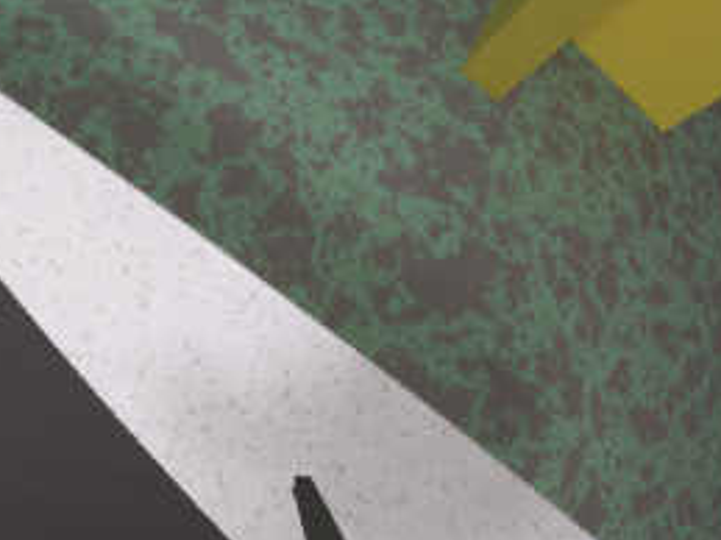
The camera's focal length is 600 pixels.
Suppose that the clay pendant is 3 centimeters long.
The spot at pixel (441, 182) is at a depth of 130 centimeters.
